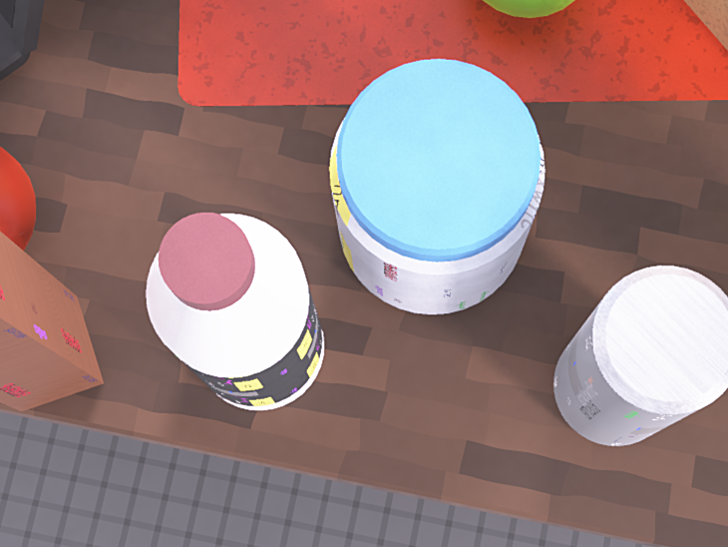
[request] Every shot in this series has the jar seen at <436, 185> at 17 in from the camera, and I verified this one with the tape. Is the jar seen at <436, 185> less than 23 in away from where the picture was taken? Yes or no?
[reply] yes
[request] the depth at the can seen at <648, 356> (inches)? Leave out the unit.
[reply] 16
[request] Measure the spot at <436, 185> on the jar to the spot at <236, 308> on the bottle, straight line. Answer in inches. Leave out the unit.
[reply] 3
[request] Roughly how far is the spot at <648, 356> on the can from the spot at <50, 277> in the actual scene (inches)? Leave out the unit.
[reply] 8
